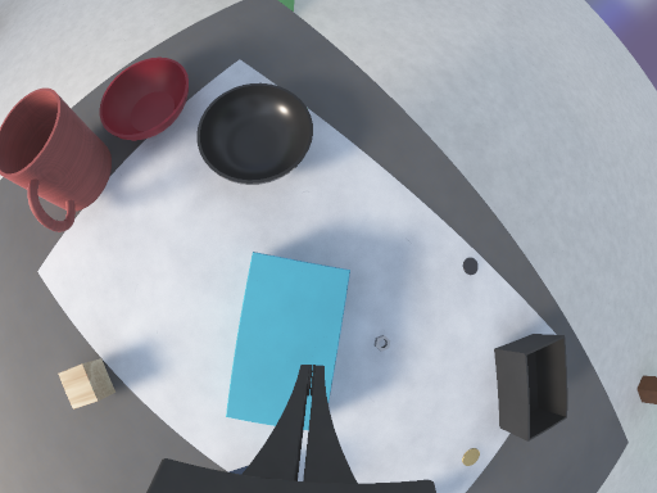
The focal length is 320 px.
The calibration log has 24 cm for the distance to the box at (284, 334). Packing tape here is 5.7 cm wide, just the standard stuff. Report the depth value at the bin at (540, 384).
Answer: about 29.3 cm
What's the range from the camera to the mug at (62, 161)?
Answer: about 19.6 cm
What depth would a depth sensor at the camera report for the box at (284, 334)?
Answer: 24 cm
